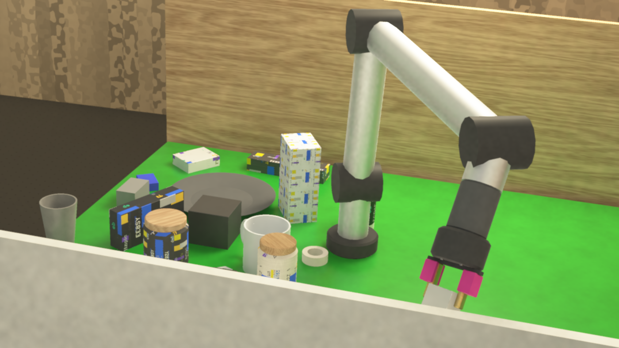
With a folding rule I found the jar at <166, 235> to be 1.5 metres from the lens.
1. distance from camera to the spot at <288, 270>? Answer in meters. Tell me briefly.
1.43 metres.
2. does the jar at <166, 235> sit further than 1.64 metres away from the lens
no
